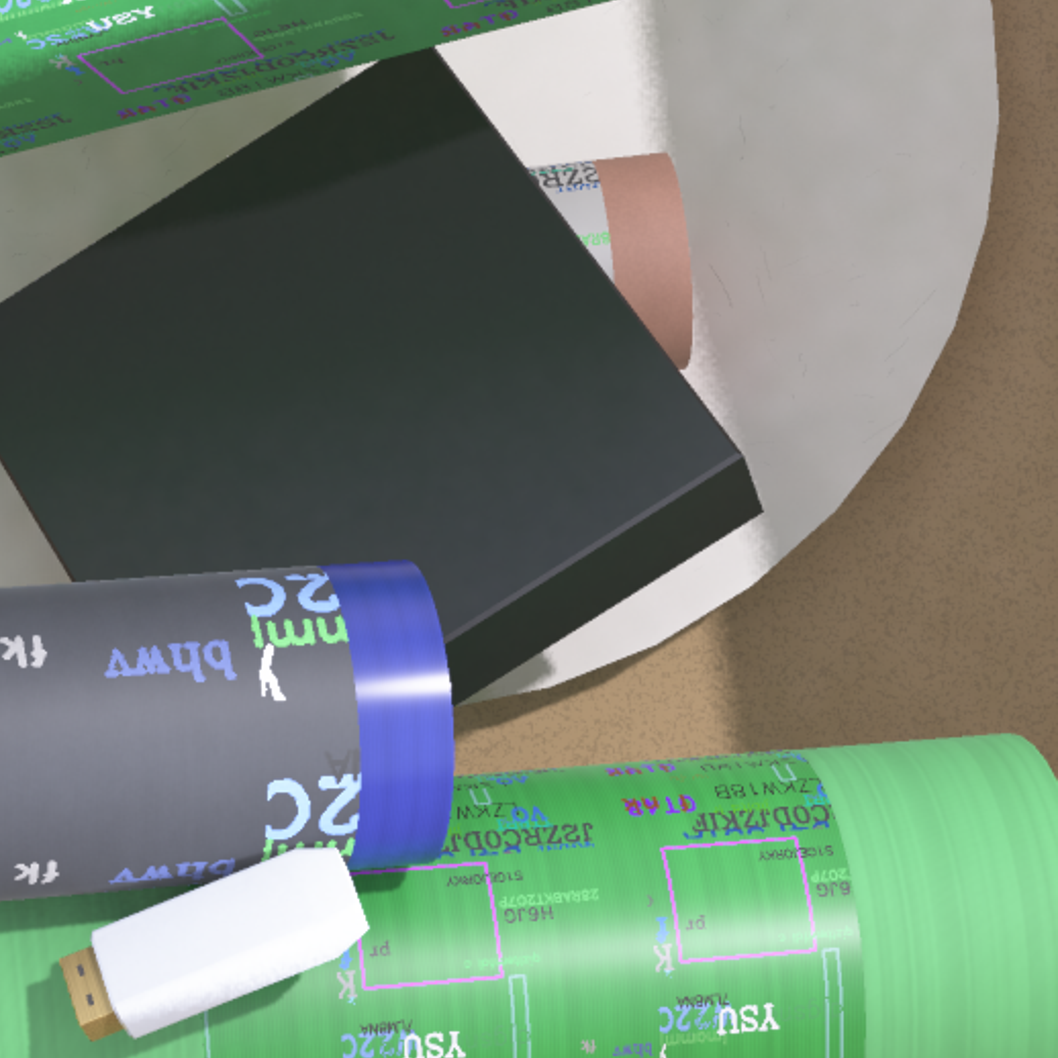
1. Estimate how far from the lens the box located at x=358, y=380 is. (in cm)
Approx. 64.9cm.
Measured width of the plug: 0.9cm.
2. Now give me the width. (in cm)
0.9cm.
